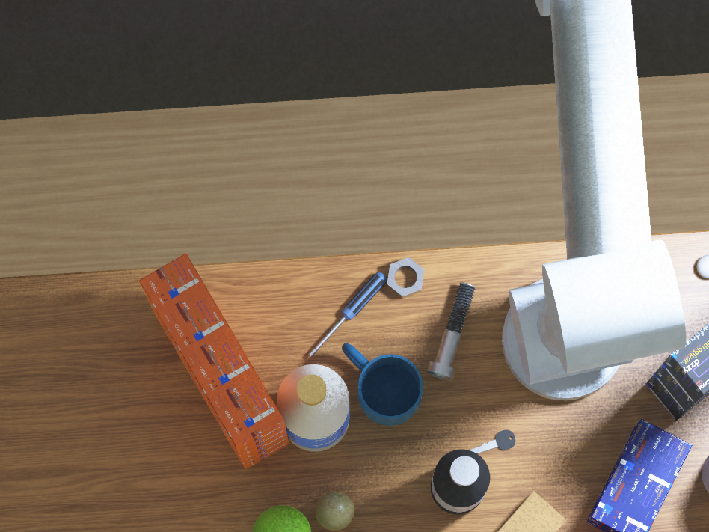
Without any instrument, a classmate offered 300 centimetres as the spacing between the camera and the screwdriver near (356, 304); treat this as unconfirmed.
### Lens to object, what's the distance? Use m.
~3.61 m

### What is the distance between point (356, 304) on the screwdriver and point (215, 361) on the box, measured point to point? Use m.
~0.32 m

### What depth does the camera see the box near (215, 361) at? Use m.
~3.32 m

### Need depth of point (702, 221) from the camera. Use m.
~4.57 m

